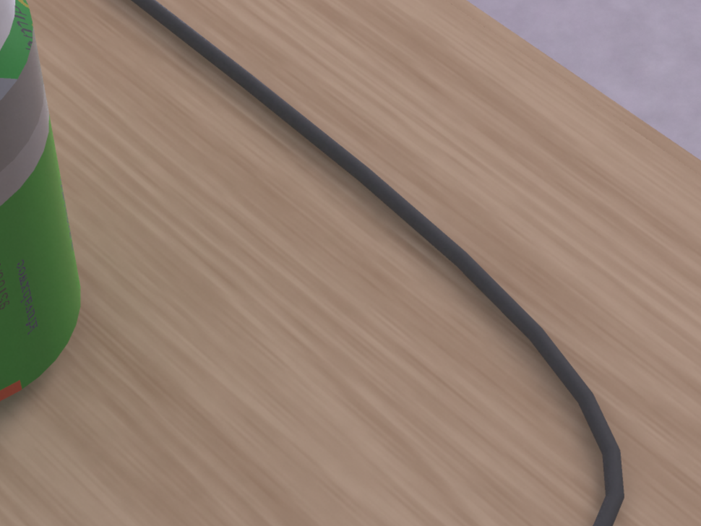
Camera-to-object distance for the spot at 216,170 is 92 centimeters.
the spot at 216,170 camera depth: 92 centimeters.
